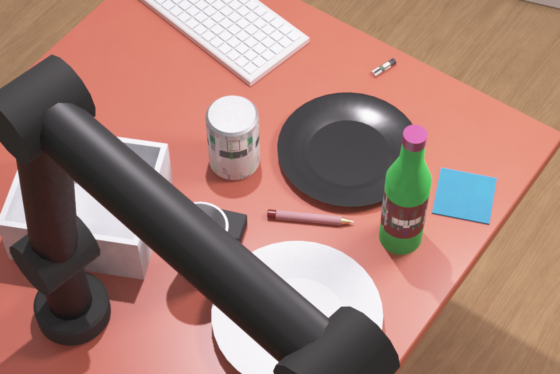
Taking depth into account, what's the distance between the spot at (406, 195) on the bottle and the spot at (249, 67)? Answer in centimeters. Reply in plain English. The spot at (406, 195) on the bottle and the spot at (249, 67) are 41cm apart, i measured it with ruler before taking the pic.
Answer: Taking depth into account, the spot at (406, 195) on the bottle and the spot at (249, 67) are 41cm apart.
